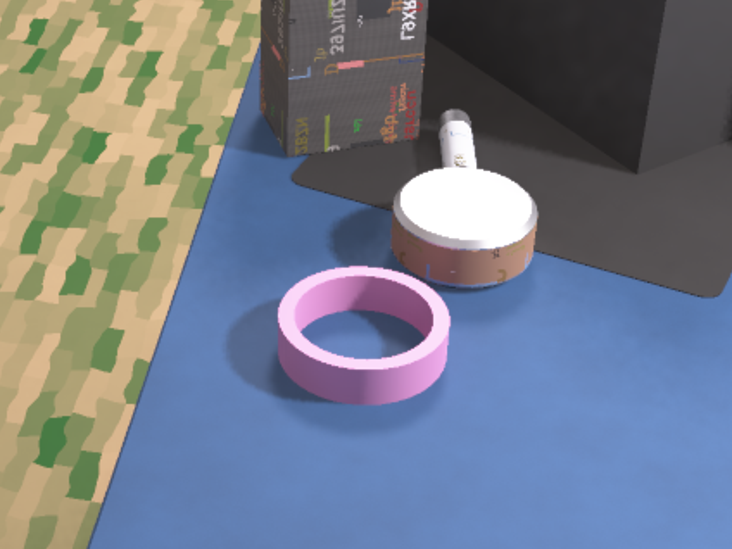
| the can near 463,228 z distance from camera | 95.5 centimeters. |
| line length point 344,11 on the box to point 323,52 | 3 centimeters. |
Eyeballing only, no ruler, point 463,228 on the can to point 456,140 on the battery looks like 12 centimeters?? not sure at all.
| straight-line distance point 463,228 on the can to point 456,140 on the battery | 12.3 centimeters. |
